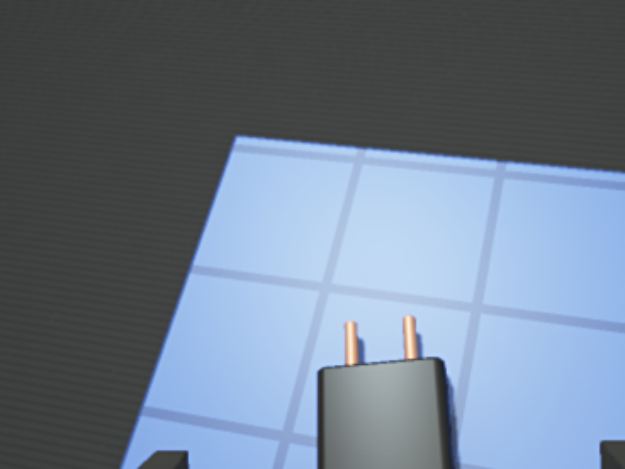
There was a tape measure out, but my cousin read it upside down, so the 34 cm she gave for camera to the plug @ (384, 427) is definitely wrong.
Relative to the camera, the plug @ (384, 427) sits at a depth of 24.4 cm.
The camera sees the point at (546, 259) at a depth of 27.2 cm.
